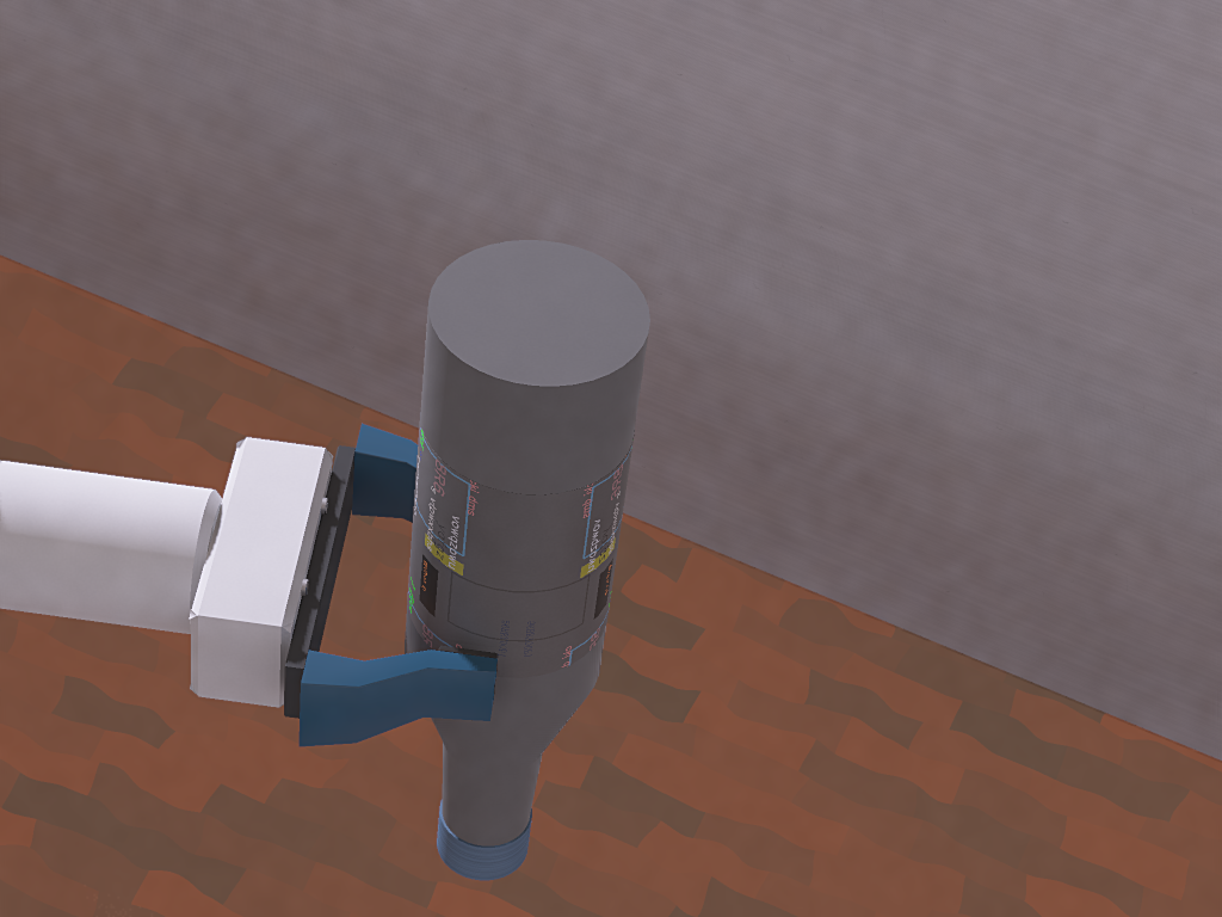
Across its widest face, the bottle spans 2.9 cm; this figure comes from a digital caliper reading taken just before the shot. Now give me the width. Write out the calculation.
Actual size = 2.9 cm, as given
There's nothing to calculate: the width is 2.9 cm.
